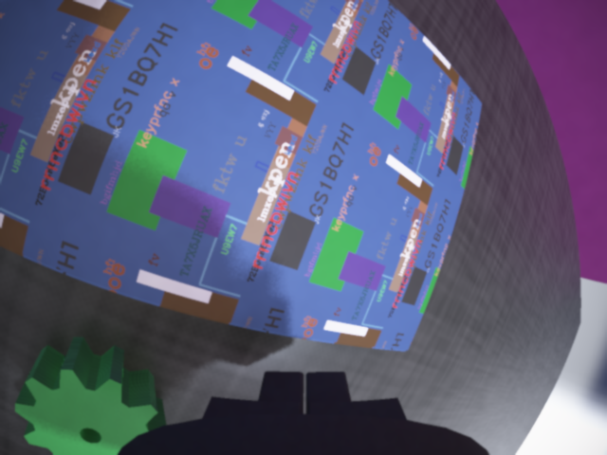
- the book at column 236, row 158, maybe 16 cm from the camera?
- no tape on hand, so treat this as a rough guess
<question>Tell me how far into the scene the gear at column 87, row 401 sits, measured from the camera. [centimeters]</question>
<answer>5.7 cm.</answer>
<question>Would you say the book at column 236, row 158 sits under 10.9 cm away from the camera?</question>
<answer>Yes.</answer>
